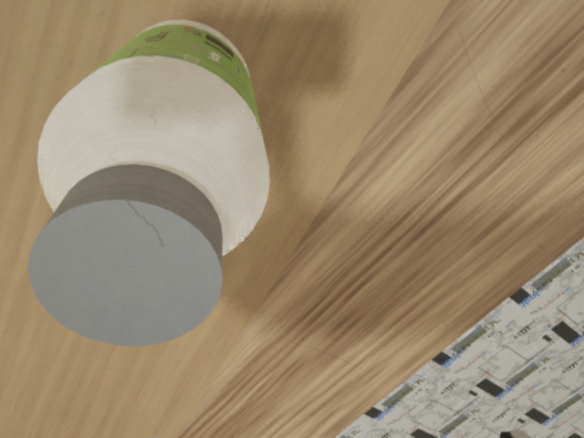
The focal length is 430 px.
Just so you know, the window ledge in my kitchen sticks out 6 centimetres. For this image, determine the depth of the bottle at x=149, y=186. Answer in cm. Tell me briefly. About 6.8 centimetres from the camera.
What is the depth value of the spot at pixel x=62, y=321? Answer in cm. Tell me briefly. It's about 7.3 centimetres away.
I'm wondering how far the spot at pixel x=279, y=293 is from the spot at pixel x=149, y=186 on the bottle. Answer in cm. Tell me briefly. Approximately 17.5 centimetres.
